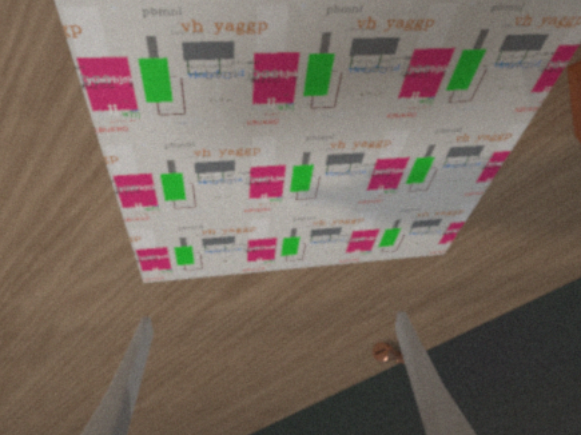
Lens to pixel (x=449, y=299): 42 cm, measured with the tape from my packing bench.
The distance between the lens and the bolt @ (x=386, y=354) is 46.8 cm.
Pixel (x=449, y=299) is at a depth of 42 cm.
